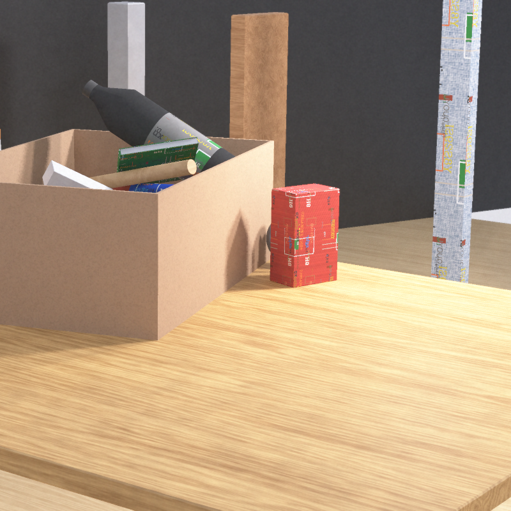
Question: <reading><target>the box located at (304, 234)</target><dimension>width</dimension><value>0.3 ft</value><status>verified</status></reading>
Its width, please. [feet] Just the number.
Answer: 0.3

